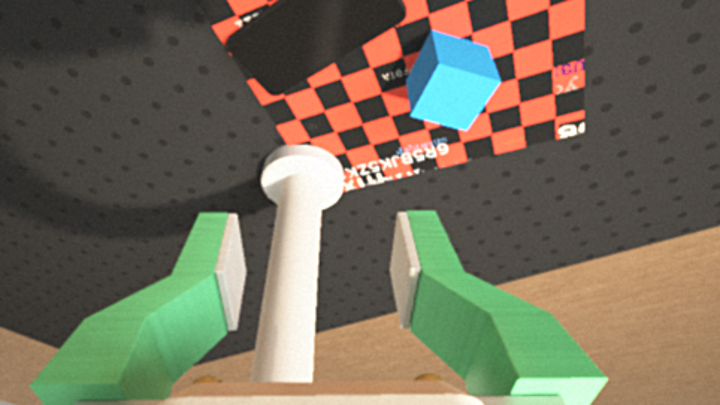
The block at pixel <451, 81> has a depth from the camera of 0.341 m.
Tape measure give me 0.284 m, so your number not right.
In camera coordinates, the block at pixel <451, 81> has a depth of 0.284 m.
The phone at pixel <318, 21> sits 0.288 m from the camera.
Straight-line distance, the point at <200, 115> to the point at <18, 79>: 0.146 m.
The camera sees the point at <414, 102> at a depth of 0.303 m.
